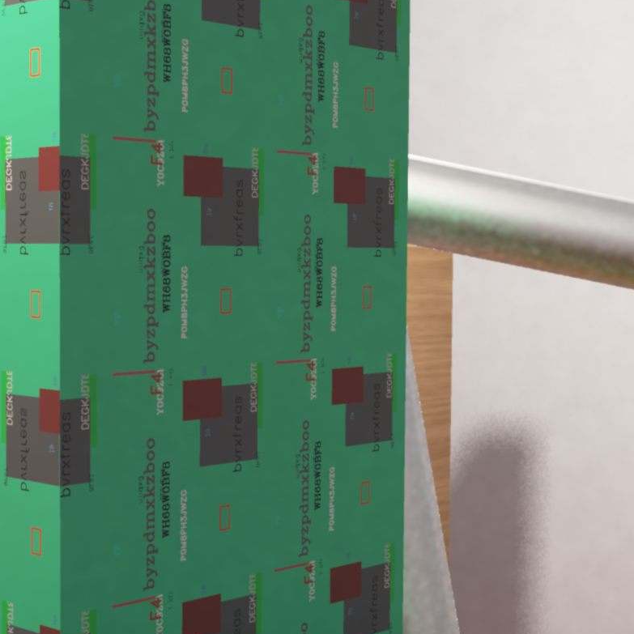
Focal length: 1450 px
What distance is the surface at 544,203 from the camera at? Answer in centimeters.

about 81.7cm

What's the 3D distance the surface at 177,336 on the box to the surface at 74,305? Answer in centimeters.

about 4.9cm

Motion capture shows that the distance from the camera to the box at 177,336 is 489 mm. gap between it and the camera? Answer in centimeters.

48.9cm

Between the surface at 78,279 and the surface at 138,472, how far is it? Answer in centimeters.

about 6.8cm

